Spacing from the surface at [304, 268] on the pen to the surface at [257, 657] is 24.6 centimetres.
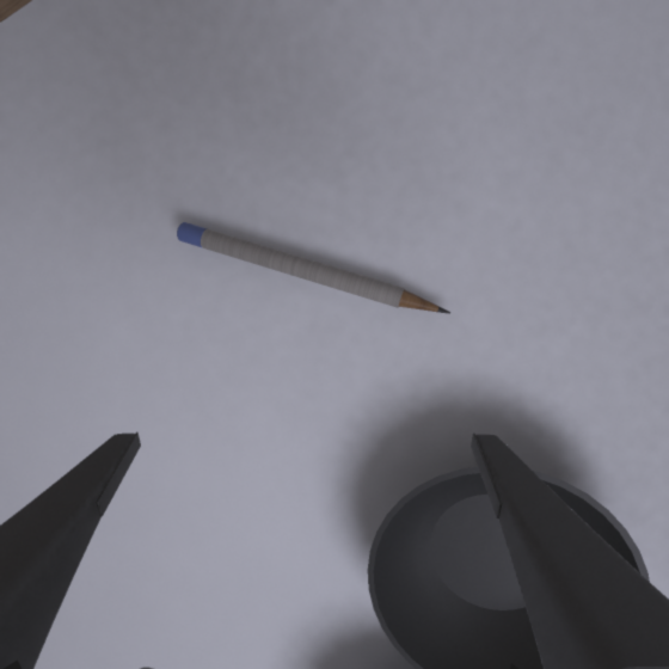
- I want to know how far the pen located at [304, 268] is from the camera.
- 24.5 centimetres
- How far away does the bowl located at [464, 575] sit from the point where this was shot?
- 26.2 centimetres
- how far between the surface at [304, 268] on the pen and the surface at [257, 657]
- 24.6 centimetres
